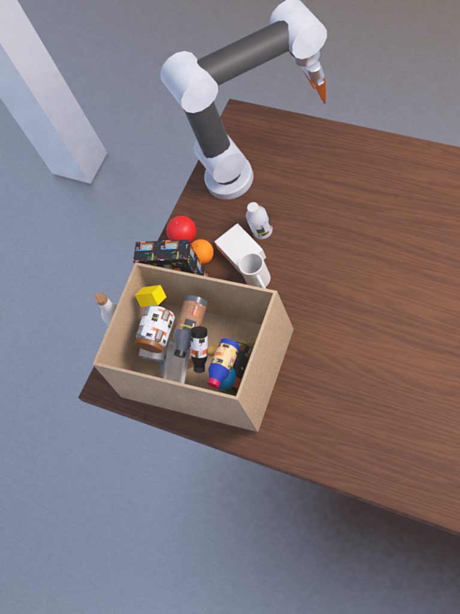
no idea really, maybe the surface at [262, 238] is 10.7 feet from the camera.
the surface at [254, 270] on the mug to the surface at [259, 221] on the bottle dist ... 0.5 feet
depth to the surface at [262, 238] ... 9.8 feet
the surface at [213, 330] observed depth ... 9.4 feet
